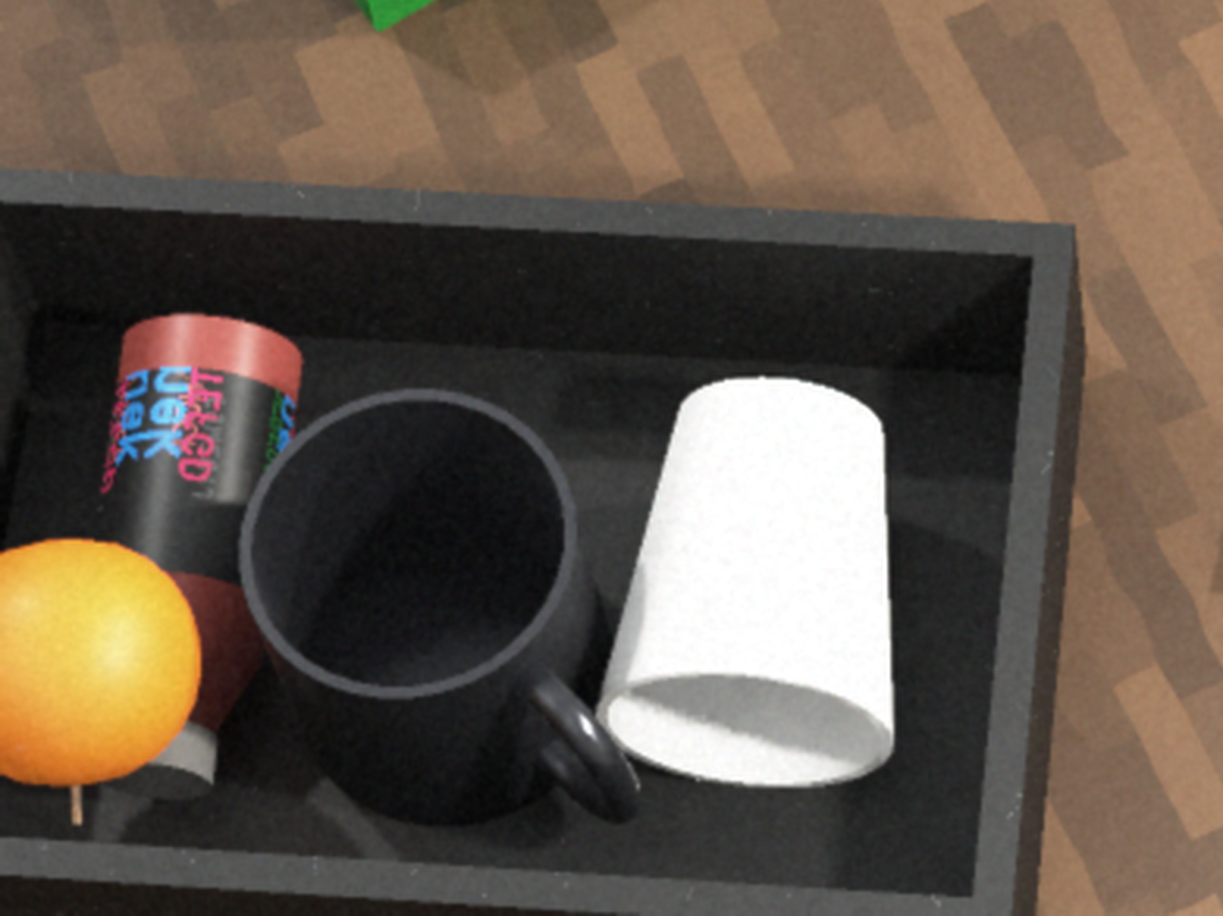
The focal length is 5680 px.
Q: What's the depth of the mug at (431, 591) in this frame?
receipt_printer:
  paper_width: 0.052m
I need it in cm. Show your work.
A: True size ≈ 8.4 cm
Edges: (277, 671), (594, 582)
Apparent size = sqrt((594 - 277)^2 + (671 - 582)^2) = 329 px
Distance from the camera = focal length * true size / apparent size = 5680 * 8.4 / 329 = 145.0 cm
